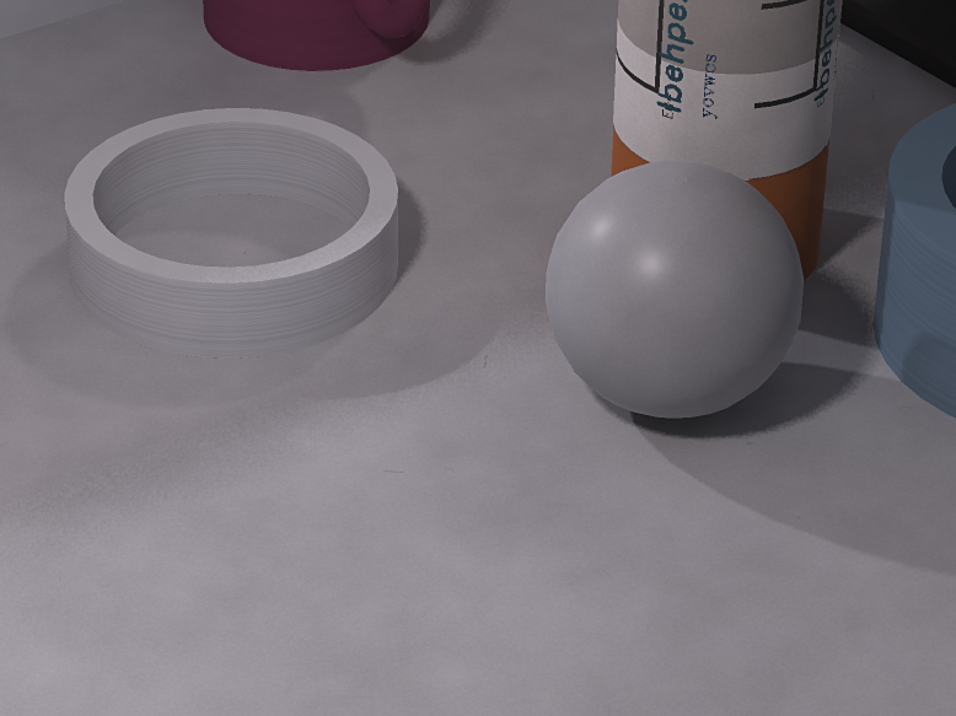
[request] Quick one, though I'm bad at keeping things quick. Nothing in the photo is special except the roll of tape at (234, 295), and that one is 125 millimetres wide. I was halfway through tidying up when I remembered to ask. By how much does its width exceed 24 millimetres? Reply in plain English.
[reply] That would be 101 millimetres.
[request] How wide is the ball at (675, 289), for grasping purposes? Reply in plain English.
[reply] 91 millimetres
